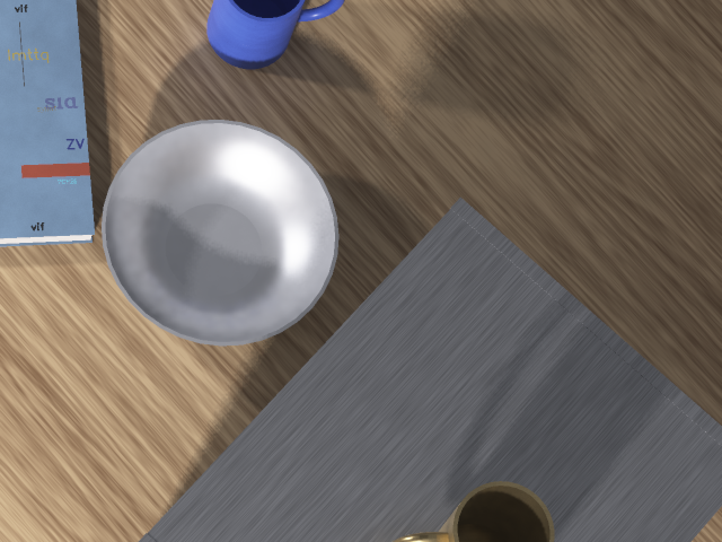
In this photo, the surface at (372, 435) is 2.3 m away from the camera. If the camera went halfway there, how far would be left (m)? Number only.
1.15
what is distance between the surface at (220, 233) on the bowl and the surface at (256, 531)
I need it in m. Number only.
0.4
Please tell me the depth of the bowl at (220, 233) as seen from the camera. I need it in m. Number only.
2.61
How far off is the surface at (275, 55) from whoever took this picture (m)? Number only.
2.65
